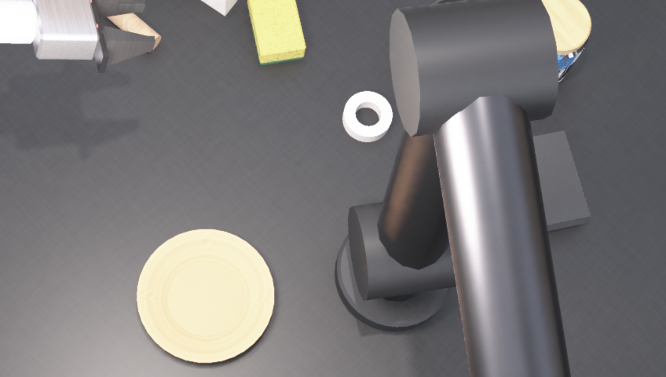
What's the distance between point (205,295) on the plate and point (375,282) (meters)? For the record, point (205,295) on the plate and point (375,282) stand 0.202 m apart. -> 0.202 m
